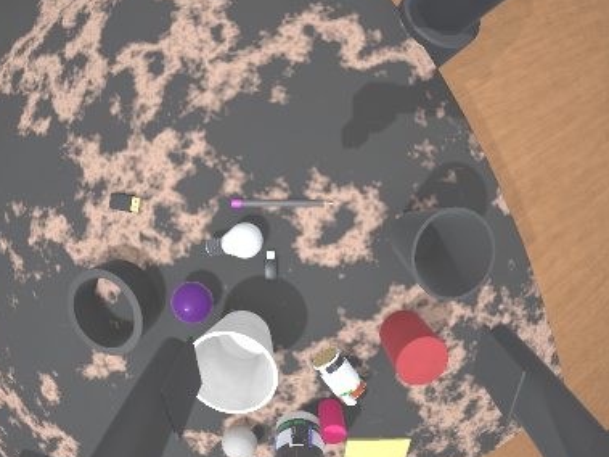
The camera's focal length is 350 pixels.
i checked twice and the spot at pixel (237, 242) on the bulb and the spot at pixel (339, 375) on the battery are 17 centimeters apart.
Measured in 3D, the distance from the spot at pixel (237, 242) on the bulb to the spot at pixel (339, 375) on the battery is 17 centimeters.
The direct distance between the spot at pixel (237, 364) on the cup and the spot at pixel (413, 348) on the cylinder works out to 18.5 centimeters.
